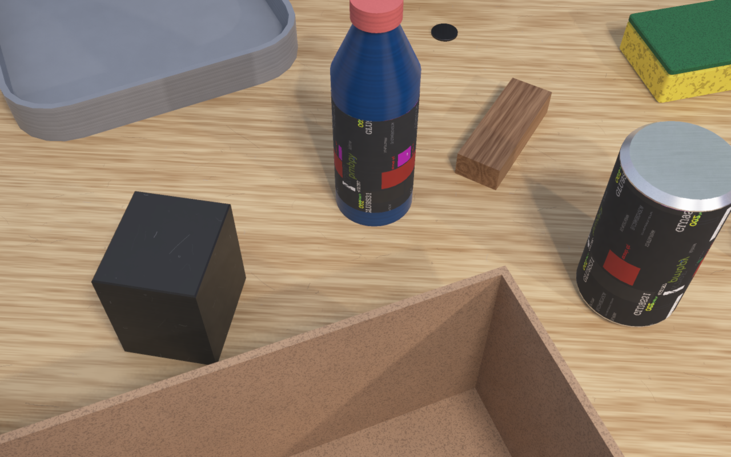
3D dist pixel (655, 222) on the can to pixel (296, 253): 23 cm
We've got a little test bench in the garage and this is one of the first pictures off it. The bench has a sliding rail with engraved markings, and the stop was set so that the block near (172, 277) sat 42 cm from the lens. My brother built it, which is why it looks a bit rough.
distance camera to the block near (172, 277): 42 cm
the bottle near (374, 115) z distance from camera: 46 cm
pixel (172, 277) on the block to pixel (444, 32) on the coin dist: 36 cm
